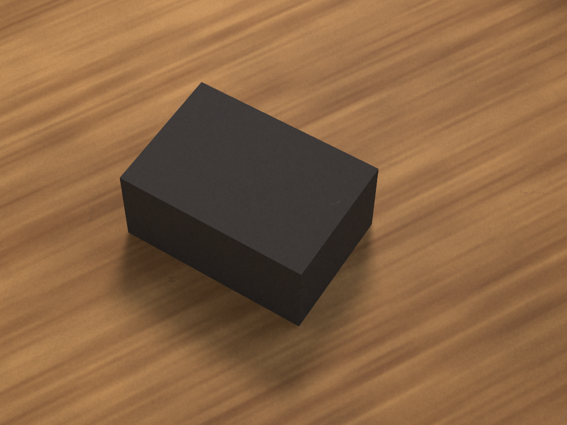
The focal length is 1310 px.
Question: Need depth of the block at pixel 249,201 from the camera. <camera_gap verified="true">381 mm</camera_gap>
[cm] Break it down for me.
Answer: Distance from the camera = 38.1 cm (from the question)
So the depth is 38.1 cm.
